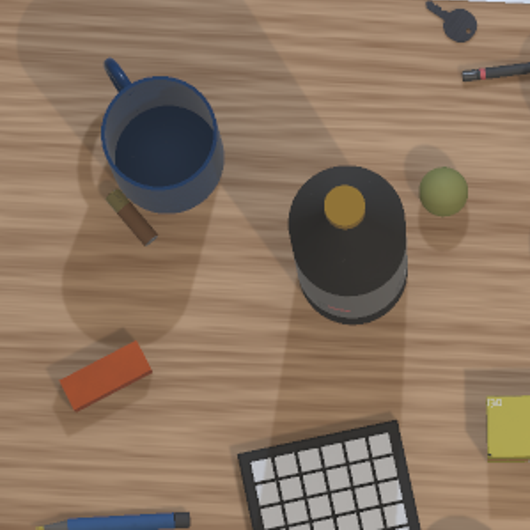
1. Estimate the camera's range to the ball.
about 3.41 meters
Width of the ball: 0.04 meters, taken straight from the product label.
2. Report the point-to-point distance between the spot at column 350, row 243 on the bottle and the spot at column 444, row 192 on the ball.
about 0.27 meters
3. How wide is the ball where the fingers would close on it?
0.04 meters
